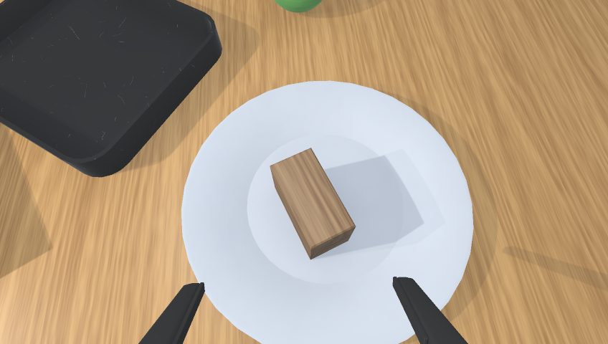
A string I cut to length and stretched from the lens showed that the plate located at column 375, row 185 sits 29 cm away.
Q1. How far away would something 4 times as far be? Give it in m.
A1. 1.16m

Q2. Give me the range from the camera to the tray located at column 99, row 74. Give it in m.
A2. 0.345m

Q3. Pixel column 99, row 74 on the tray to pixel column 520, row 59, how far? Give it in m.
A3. 0.451m

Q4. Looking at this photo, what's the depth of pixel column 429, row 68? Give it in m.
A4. 0.349m

